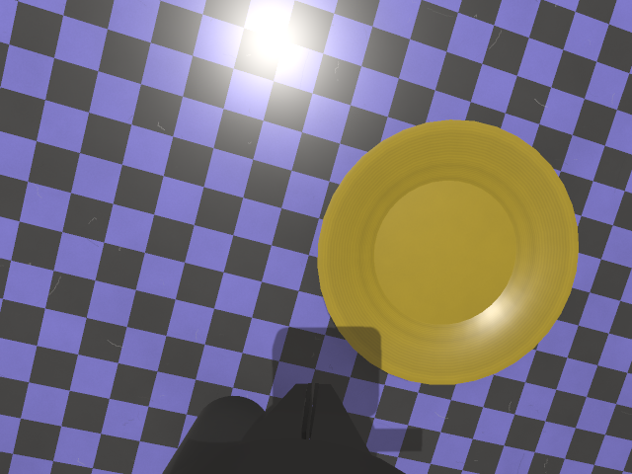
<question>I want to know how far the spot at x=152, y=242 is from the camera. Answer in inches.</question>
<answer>12 in</answer>
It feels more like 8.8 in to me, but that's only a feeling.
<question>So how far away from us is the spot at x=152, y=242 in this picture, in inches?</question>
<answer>12 in</answer>
